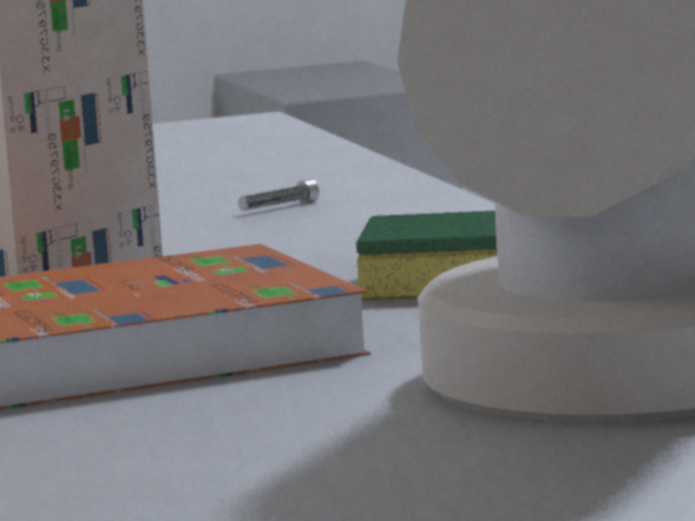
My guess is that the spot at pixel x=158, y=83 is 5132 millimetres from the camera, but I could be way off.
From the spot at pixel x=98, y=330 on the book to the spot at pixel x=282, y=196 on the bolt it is 390 millimetres.
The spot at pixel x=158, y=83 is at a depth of 4759 millimetres.
